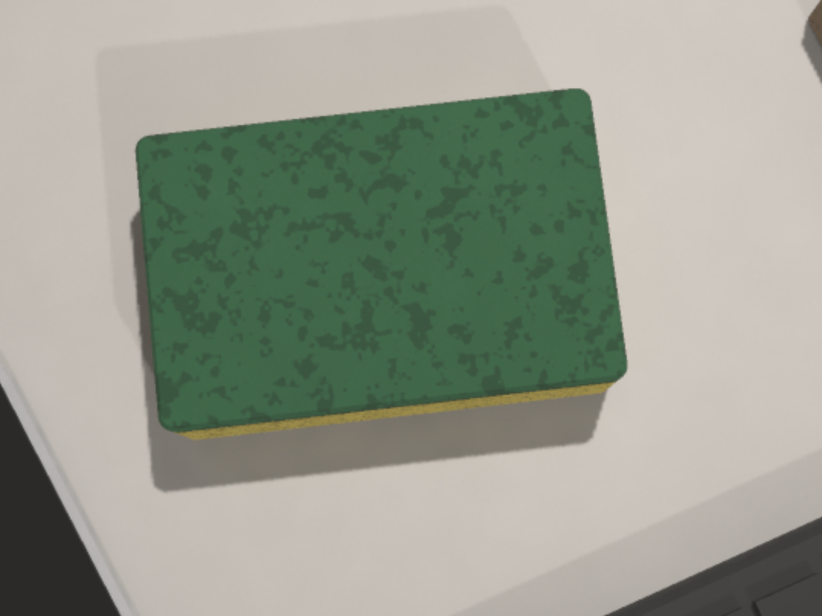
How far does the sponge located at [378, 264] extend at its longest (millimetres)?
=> close to 105 millimetres
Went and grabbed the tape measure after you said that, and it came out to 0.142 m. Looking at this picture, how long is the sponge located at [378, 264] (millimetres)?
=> It's 142 millimetres long.
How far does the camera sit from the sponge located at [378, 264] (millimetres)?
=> That's 370 millimetres.
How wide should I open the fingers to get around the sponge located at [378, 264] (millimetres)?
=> 95 millimetres
